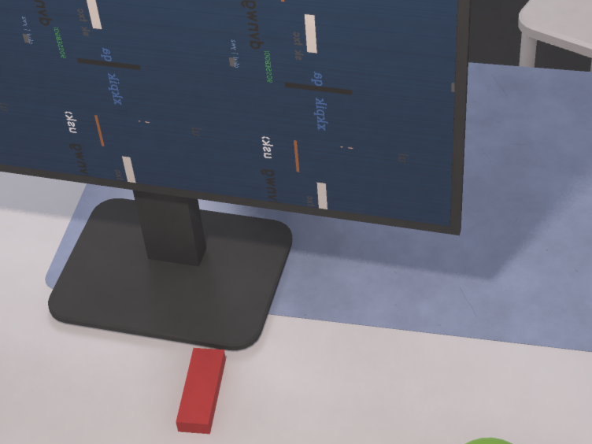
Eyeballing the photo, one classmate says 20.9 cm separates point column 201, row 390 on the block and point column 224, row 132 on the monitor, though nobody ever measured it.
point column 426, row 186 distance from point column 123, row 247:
35.9 cm
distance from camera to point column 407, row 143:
106.5 cm
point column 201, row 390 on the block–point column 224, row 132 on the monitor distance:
24.1 cm
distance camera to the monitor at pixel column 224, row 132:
111 cm
